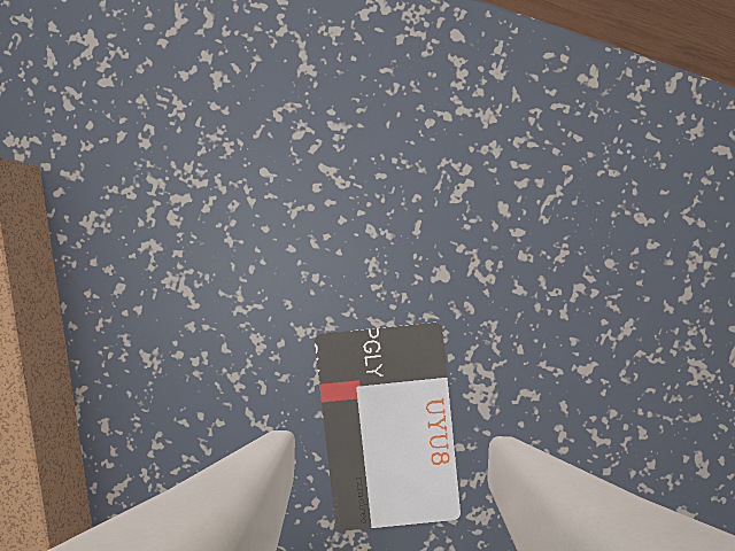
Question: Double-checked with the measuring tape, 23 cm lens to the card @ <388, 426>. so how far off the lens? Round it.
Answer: 23 cm

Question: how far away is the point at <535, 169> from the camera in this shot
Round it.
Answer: 22 cm

